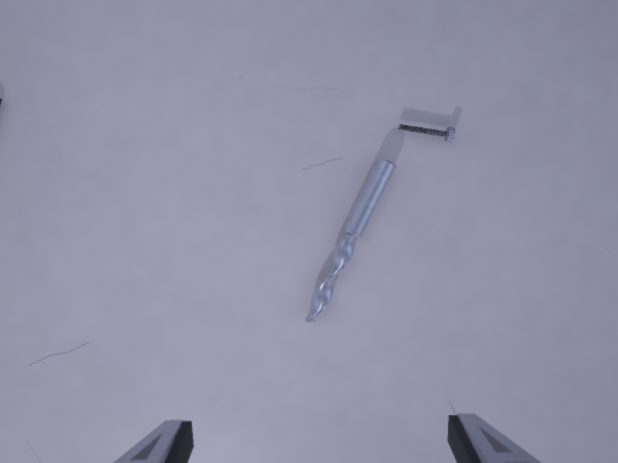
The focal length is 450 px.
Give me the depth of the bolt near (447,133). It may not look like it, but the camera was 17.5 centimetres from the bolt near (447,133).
17.5 centimetres, going by the figure you gave.
